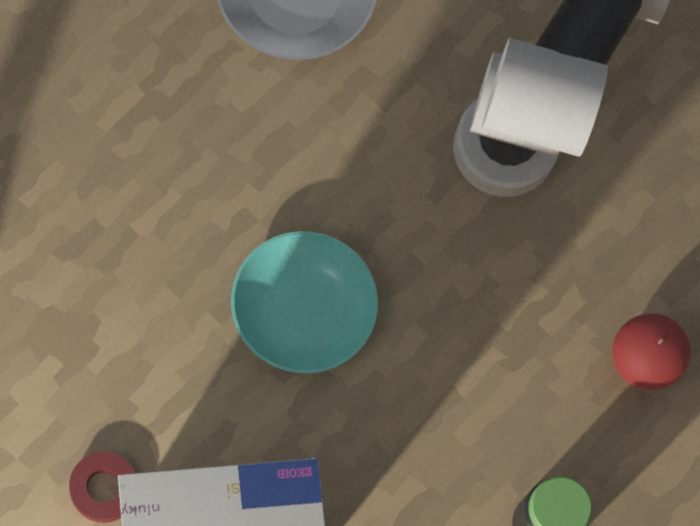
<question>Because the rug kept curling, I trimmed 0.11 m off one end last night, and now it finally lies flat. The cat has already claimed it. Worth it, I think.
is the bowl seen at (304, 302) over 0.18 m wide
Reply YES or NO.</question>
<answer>NO</answer>
